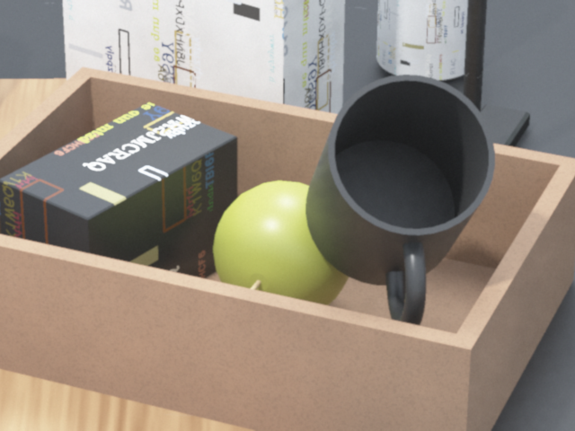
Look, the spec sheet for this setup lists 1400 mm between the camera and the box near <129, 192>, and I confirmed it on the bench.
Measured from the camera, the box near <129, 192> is 1400 mm away.
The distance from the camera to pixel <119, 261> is 1338 mm.
